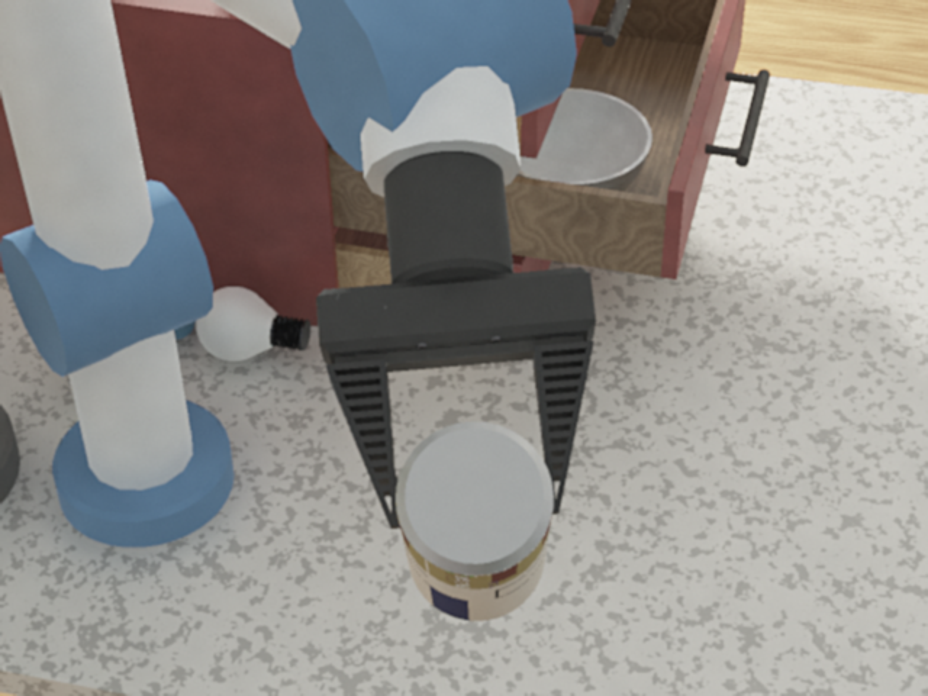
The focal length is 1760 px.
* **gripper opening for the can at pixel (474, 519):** 0.06 m.
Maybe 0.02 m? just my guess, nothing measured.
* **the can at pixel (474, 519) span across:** 0.06 m.
